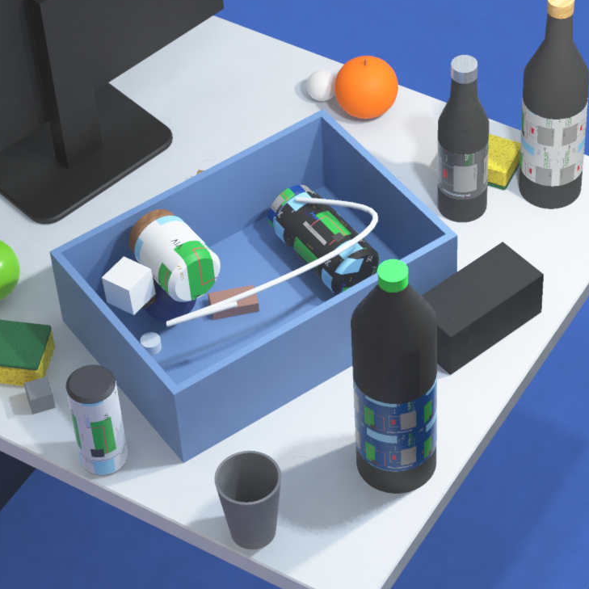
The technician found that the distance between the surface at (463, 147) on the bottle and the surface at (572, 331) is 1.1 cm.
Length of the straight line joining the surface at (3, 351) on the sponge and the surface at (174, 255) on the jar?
Roughly 0.23 meters
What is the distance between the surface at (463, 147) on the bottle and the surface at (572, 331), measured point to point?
About 1.07 meters, going by the photo. Is 1.1 cm a typo?
